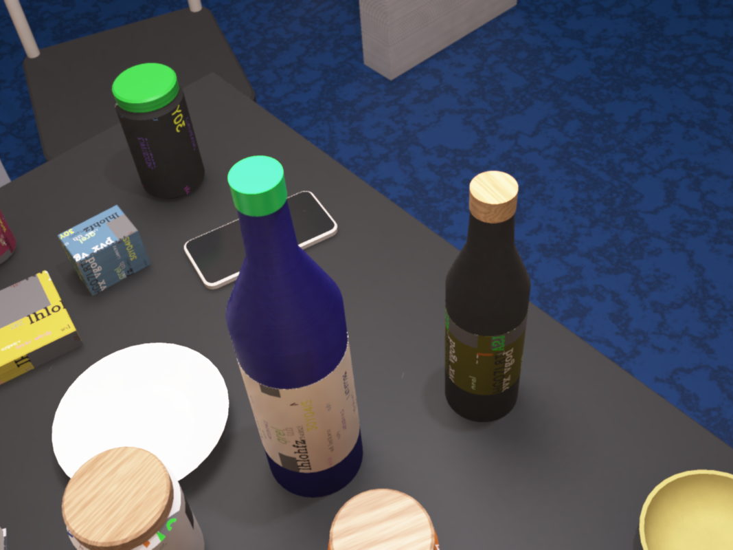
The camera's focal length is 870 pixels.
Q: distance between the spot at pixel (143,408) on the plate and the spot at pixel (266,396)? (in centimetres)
20.4 centimeters
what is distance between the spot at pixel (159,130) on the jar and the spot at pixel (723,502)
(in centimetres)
58.2 centimeters
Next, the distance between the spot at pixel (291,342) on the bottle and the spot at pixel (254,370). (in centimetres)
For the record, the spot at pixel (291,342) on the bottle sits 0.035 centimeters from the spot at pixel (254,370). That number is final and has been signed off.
0.035 centimeters can't be right. It looks like about 4.1 centimeters.
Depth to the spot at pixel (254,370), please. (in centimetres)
54.9 centimeters
